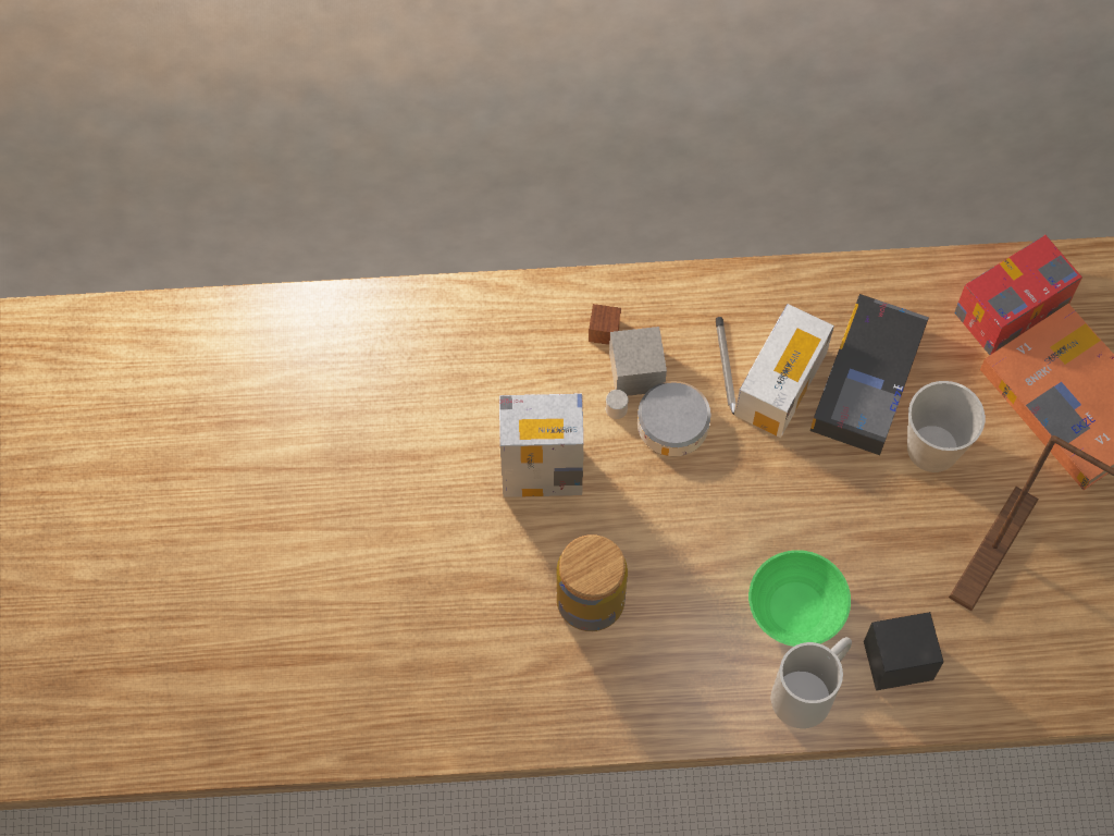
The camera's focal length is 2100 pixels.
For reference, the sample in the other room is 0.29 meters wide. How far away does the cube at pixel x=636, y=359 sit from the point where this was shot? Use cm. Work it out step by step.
True span ≈ 6.1 cm
Opposite edges: (612, 365), (663, 357)
Span in pixels = sqrt((663 - 612)^2 + (365 - 357)^2) = 52 px
Depth = focal length * true span / span in pixels = 2100 * 6.1 / 52 = 246.3 cm
